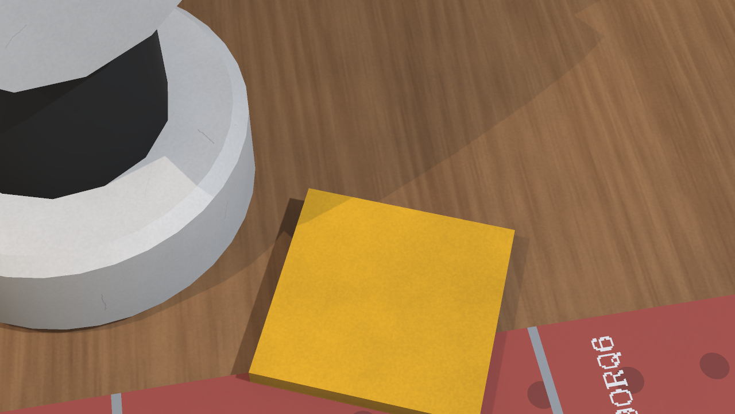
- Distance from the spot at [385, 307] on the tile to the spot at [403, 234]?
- 0.024 meters.
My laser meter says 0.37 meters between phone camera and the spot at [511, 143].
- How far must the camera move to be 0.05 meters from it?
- 0.32 meters.
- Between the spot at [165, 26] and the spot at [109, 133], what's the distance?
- 0.061 meters.
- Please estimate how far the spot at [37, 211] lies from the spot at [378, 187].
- 0.11 meters.
